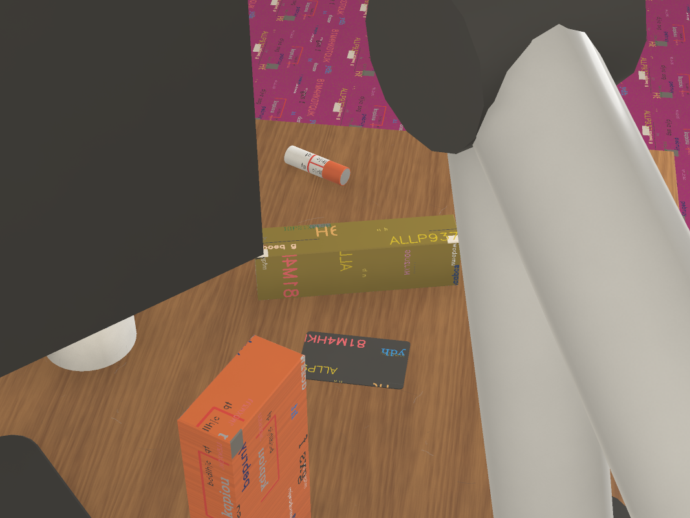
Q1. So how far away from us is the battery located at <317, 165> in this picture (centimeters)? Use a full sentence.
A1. The battery located at <317, 165> has a depth from the camera of 118.9 cm.

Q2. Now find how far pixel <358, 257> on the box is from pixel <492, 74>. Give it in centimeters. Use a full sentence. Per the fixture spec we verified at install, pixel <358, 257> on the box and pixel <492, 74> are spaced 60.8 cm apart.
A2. The distance from pixel <358, 257> on the box to pixel <492, 74> is 60.8 cm.

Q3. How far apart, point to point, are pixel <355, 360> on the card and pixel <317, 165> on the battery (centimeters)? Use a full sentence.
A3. A string stretched from pixel <355, 360> on the card to pixel <317, 165> on the battery would measure 27.1 cm.

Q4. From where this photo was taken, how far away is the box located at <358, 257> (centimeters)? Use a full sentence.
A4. The box located at <358, 257> is at a depth of 114.2 cm.

